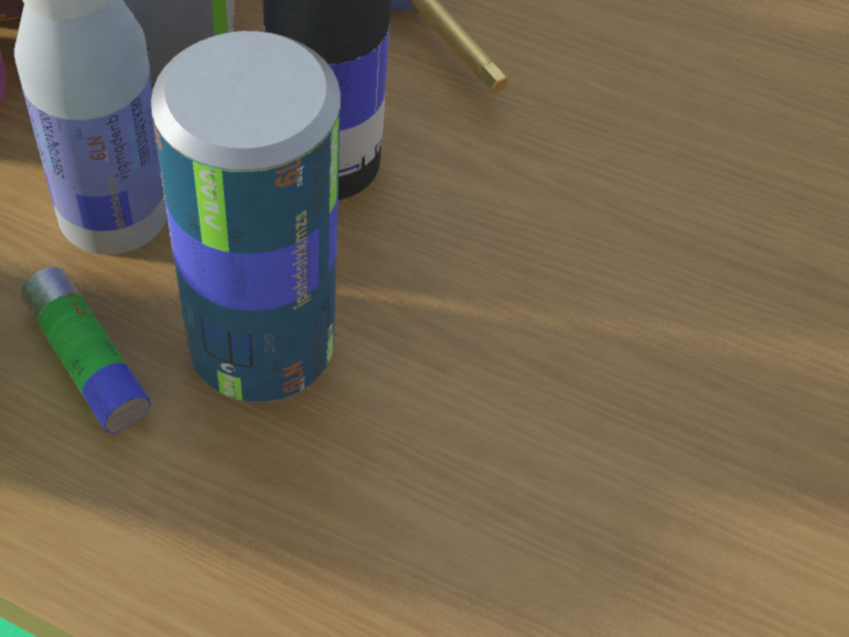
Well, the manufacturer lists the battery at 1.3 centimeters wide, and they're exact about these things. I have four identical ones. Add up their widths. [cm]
That would be 5.2 centimeters.
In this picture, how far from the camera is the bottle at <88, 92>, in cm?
Depth: 29.8 centimeters.
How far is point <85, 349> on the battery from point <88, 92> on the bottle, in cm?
I get 6.6 centimeters.
